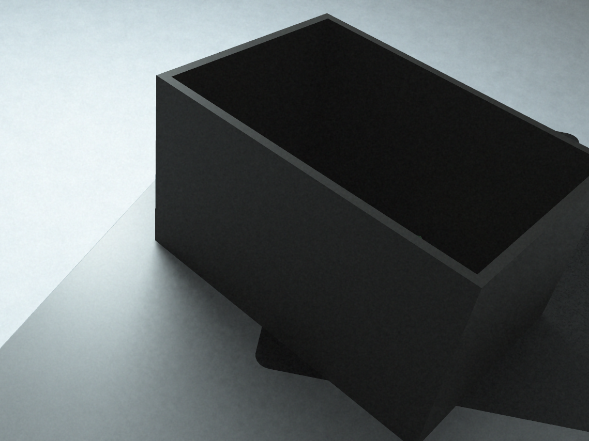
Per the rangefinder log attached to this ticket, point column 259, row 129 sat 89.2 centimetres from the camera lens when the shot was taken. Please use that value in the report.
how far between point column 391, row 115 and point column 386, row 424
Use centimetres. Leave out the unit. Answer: 36.1
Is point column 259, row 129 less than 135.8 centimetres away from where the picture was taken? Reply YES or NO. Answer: YES
